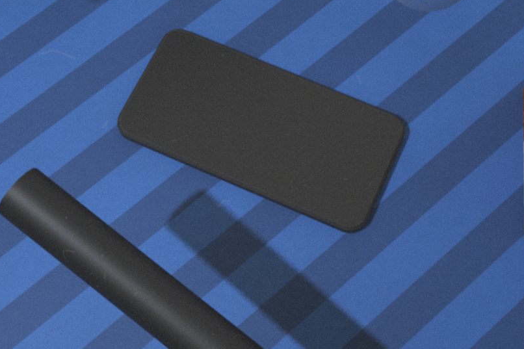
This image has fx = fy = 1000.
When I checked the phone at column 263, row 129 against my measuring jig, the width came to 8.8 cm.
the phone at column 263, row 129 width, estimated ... 8.8 cm
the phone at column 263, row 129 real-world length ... 18.1 cm
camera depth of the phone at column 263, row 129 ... 66.7 cm
